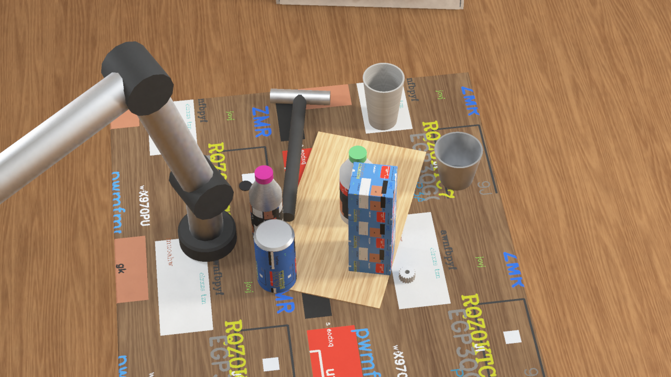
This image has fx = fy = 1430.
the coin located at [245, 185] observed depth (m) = 2.51
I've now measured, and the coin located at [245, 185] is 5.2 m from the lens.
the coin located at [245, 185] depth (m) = 5.2
